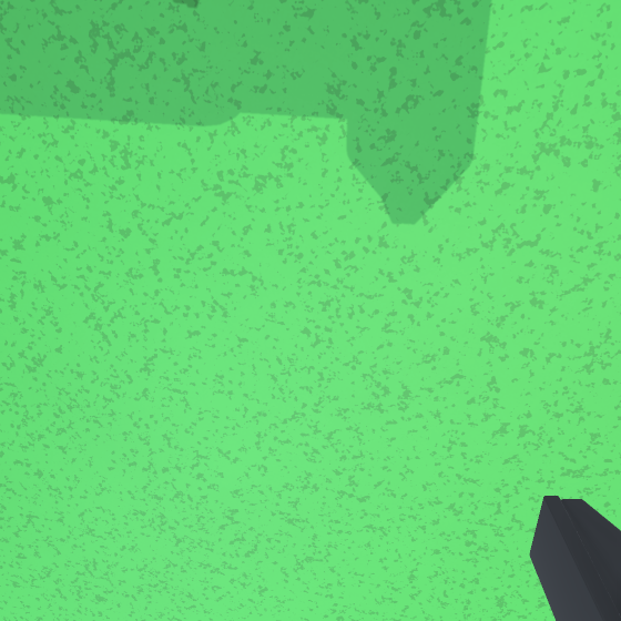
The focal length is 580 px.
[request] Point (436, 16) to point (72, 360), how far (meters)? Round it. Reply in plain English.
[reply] About 0.14 m, straight-line.
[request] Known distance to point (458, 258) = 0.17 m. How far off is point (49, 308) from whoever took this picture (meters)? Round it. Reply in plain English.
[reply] The depth is 0.19 m.
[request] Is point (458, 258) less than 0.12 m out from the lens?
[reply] no
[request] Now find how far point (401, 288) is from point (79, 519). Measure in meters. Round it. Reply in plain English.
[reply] I get 0.16 m.
